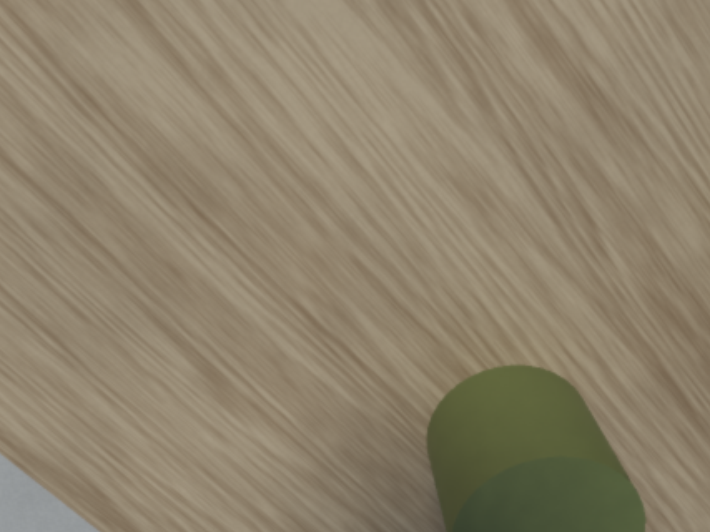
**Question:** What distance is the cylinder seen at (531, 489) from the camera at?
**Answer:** Approximately 146 mm

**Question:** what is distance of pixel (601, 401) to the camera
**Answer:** Approximately 178 mm

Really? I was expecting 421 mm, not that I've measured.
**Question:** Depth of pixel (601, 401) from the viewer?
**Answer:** Approximately 178 mm

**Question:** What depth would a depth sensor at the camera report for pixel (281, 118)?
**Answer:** Approximately 147 mm

